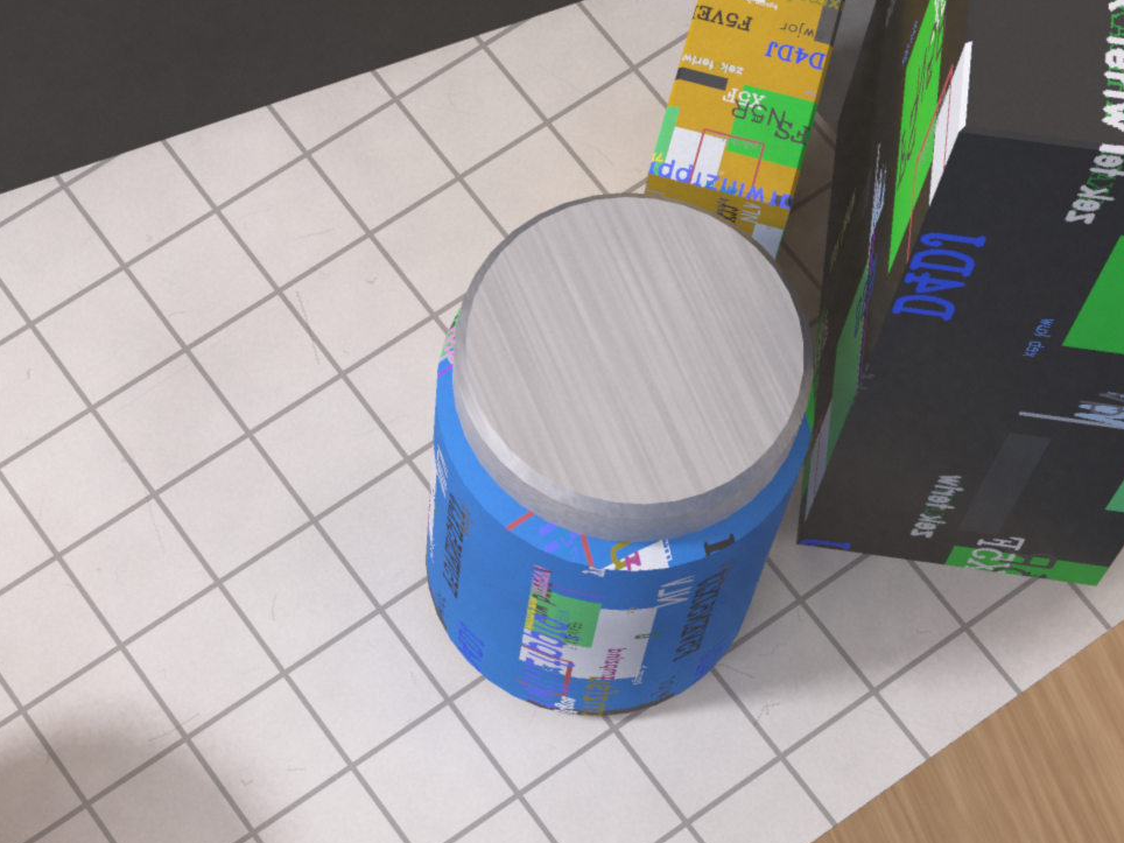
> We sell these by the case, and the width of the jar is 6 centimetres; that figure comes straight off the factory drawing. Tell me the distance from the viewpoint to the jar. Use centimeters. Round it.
45 centimetres.
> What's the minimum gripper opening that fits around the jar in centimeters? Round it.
6 centimetres.
